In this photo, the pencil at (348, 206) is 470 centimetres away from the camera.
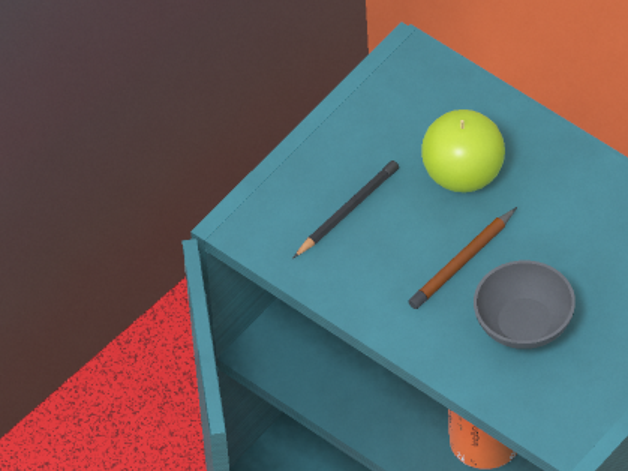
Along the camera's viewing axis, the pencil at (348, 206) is 470 centimetres out.
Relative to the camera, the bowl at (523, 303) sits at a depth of 464 centimetres.
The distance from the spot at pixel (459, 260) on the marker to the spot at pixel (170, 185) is 70 centimetres.
